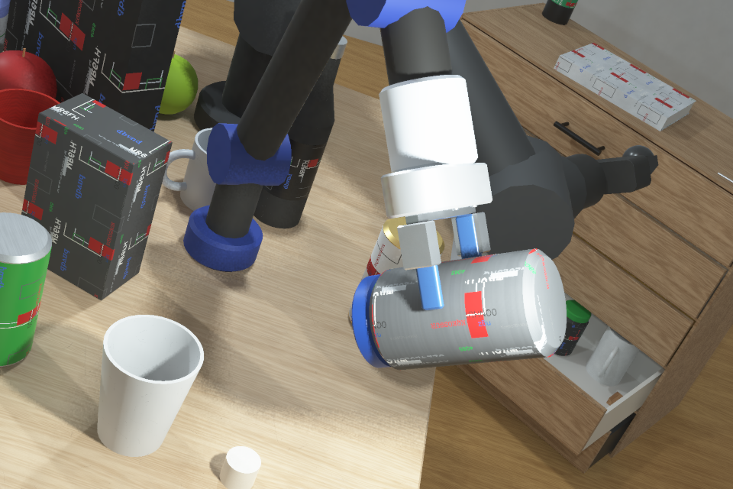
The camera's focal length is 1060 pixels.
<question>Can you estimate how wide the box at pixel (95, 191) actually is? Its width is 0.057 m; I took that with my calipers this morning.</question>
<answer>According to the information above, 0.057 m.</answer>
